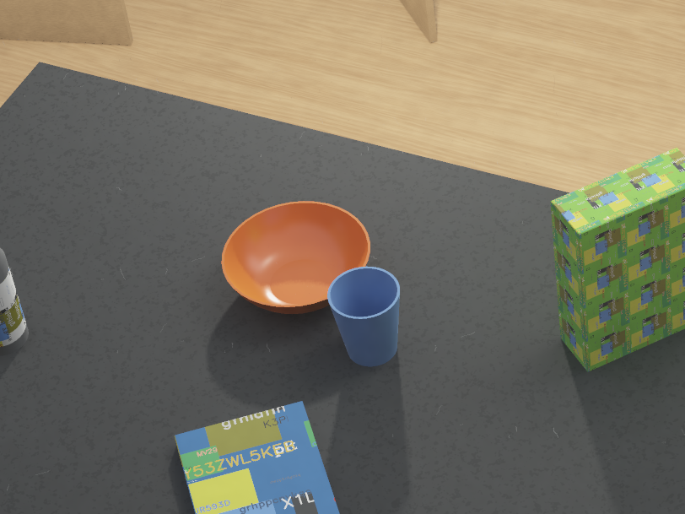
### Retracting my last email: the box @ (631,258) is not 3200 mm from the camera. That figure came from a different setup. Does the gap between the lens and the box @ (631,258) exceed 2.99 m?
no

